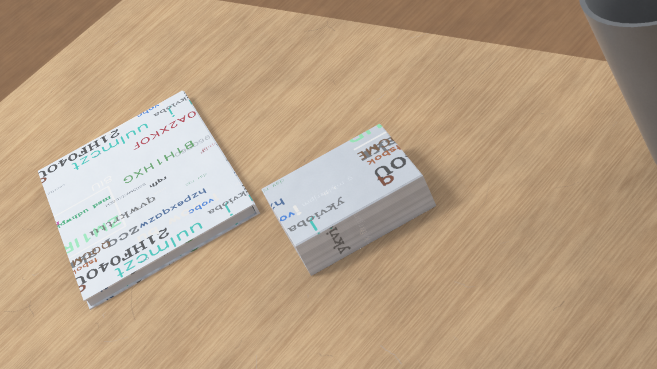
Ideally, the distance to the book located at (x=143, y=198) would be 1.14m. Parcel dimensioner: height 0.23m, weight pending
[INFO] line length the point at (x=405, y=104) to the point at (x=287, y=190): 0.121m.
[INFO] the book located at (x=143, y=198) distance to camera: 0.906m.
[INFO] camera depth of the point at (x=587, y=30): 2.398m.
